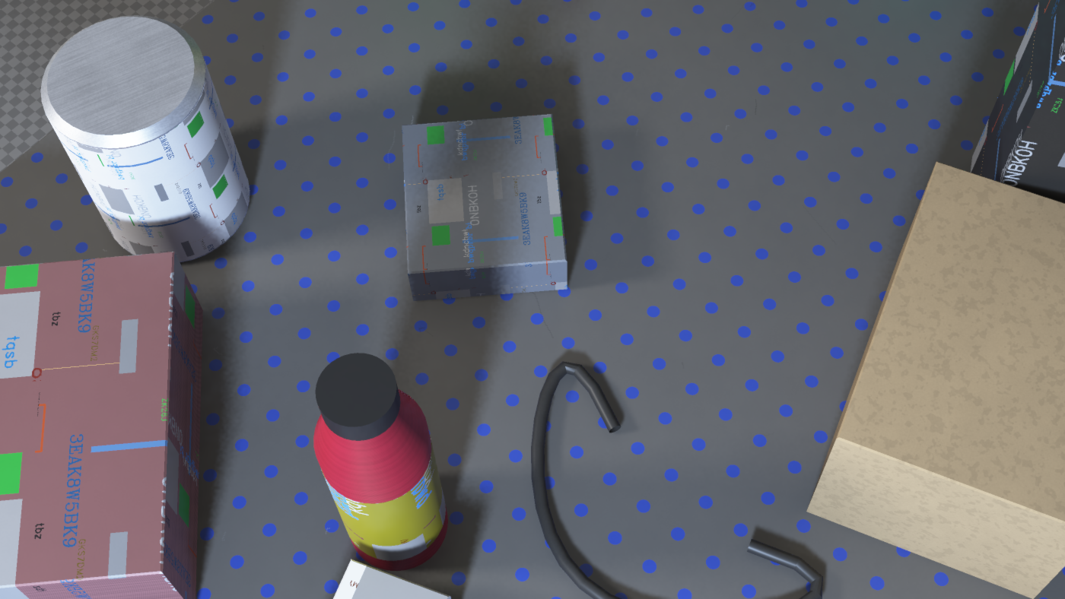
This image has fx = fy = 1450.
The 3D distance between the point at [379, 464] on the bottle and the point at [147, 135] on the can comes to 19.3 cm.
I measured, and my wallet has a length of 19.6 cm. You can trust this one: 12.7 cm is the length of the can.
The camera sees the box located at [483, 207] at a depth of 72 cm.
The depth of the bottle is 56.2 cm.
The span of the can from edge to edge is 7.3 cm.
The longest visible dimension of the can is 12.7 cm.
